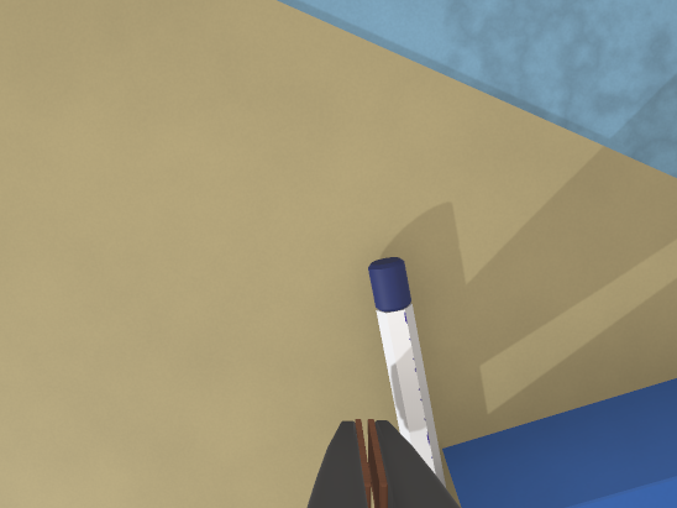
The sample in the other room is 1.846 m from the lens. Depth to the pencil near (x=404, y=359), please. 0.147 m
